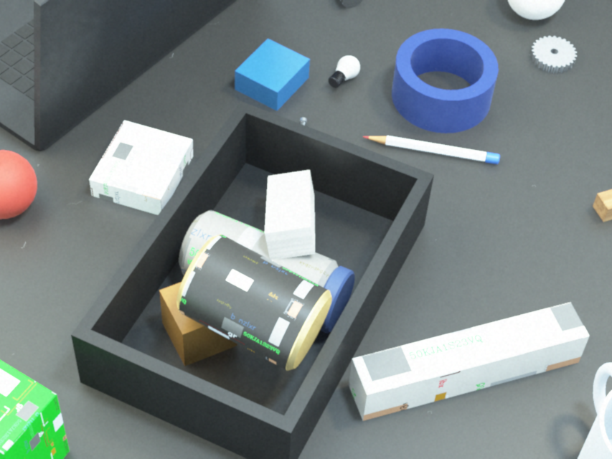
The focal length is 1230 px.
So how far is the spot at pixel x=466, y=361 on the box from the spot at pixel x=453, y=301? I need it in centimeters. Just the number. 10.3
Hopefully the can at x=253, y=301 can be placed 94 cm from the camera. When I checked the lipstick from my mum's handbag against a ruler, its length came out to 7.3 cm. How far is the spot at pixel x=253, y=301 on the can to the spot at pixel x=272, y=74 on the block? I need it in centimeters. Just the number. 36.2
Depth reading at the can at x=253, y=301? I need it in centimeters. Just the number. 97.6
